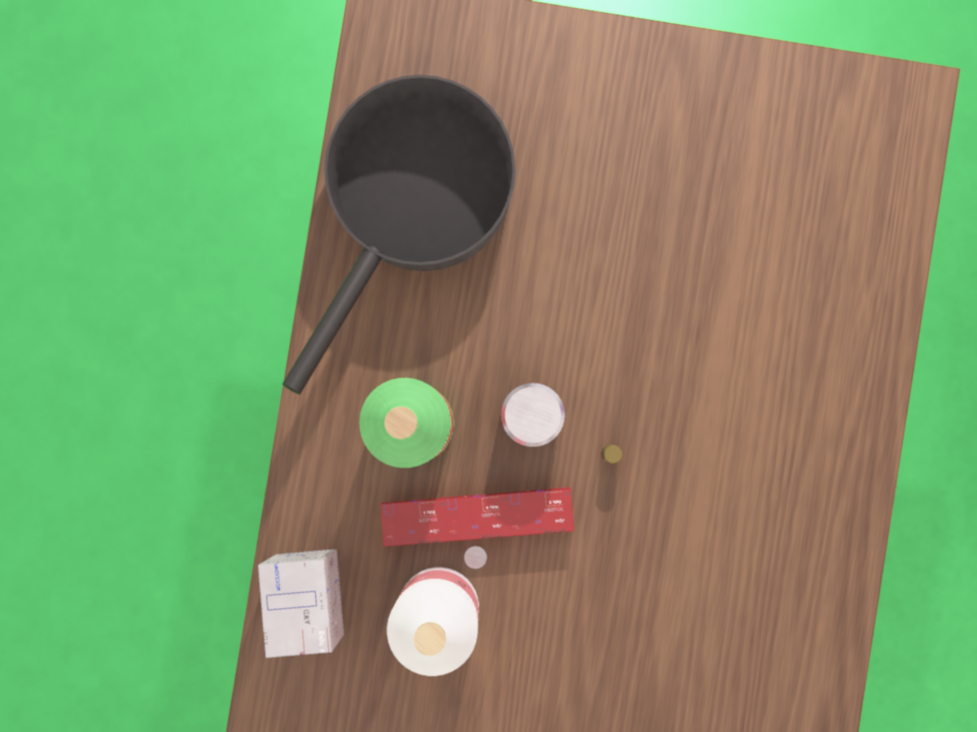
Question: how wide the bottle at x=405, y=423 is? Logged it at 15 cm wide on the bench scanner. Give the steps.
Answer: True span ~ 15.0 cm (given)
Answer: 15.0 cm
